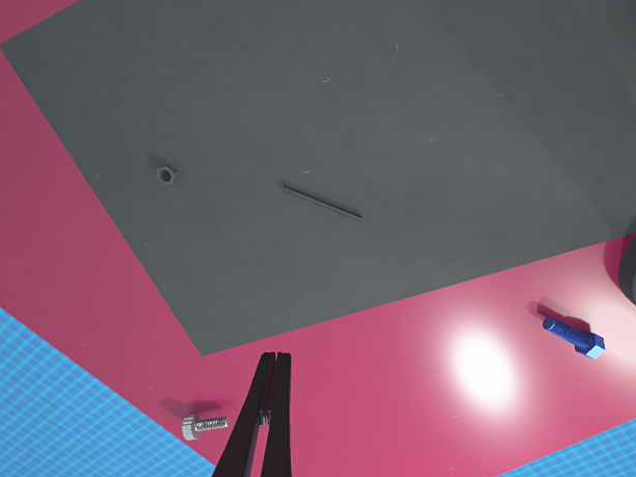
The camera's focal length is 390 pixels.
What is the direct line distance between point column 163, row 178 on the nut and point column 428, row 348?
~0.26 meters
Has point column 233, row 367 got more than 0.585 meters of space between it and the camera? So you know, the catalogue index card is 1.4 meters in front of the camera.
nope
